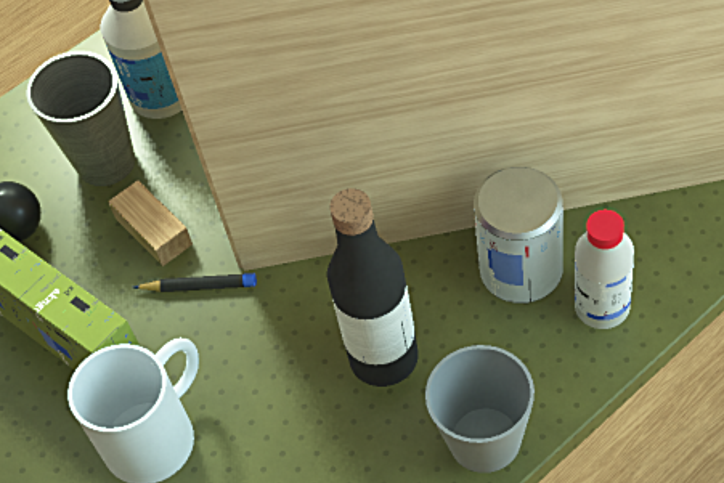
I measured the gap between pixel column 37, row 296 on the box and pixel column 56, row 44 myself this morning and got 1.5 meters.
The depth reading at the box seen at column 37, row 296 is 1.25 meters.
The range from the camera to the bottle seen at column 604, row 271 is 1.2 meters.
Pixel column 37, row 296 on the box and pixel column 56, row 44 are 1.5 meters apart.
